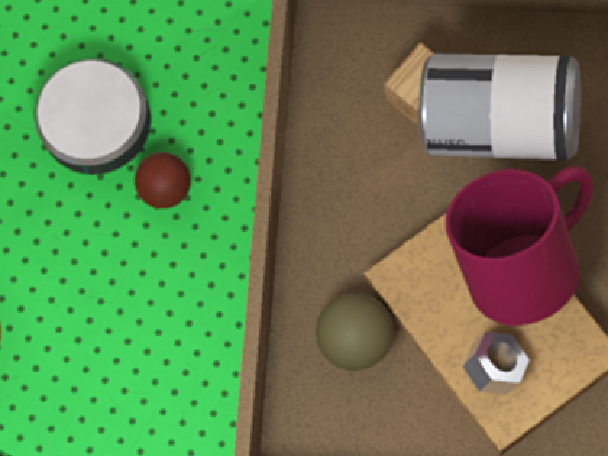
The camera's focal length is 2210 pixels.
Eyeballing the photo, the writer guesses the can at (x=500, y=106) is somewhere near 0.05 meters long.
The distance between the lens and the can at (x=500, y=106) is 1.56 meters.
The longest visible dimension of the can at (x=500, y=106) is 0.11 meters.
